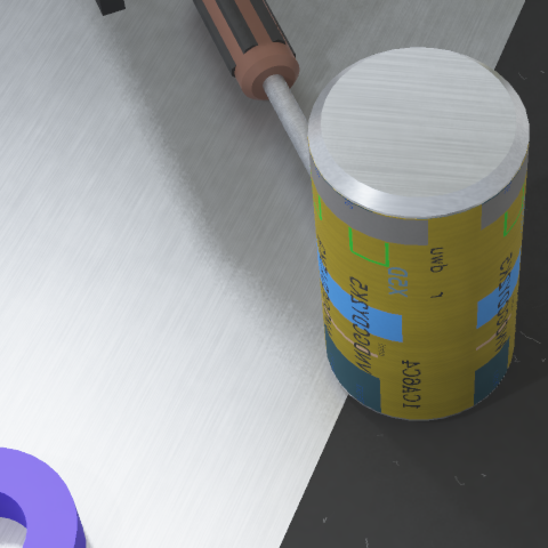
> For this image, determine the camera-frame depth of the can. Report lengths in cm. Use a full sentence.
The scene depth at the can is 50.6 cm.
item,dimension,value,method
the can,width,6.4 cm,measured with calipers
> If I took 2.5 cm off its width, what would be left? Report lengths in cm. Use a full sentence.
That comes to 3.9 cm.
